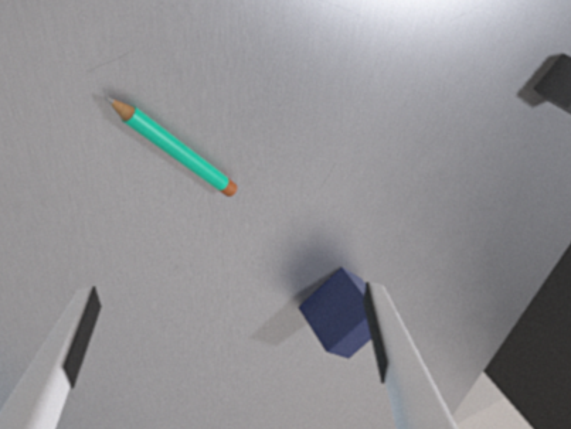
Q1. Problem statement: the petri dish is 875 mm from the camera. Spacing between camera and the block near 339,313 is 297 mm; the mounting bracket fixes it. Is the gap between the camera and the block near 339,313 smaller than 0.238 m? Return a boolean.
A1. false

